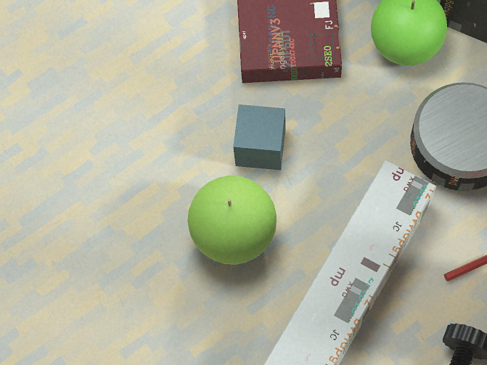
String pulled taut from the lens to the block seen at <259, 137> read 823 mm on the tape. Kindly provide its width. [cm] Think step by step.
Distance from the camera ~ 82.3 cm, as given
Edge pixels: (235, 134), (284, 139)
Size in the image = sqrt((284 - 235)**2 + (139 - 134)**2) = 49 px
Focal length ~ 1090 px
Actual size = distance from the camera * size in the image / focal length = 82.3 * 49 / 1090 = 3.7 cm
